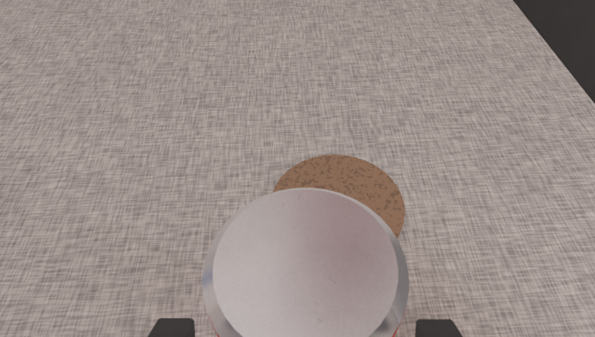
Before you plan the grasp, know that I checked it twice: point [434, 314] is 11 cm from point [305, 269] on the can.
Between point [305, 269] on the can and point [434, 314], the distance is 11 cm.
